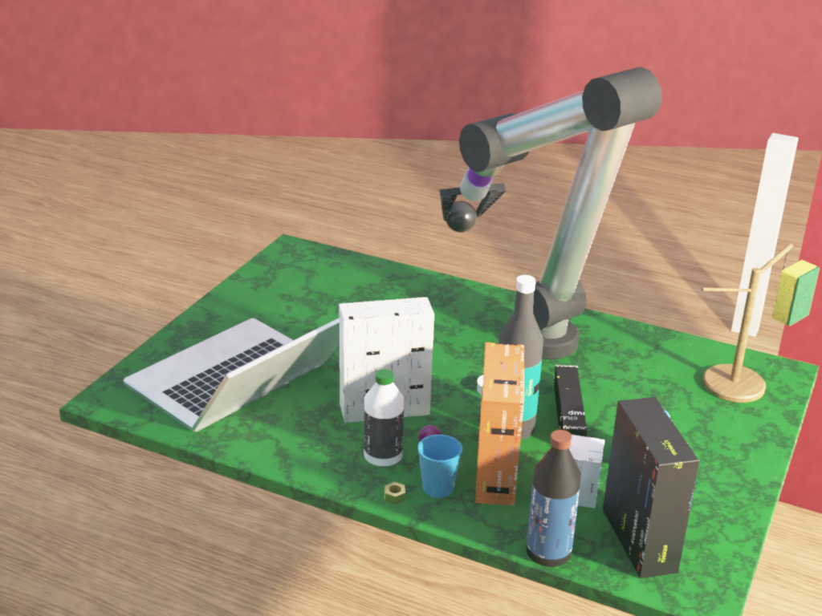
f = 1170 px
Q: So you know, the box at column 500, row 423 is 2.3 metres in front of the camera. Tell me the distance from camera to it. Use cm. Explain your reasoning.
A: Depth = 230.0 cm (your figure)
There's nothing to calculate: the depth is 230.0 cm.
